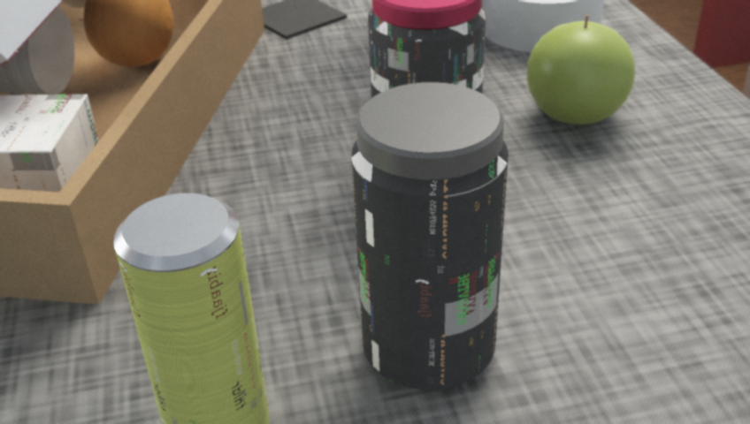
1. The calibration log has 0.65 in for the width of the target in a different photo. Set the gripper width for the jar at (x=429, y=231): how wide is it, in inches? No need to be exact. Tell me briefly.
roughly 3 in
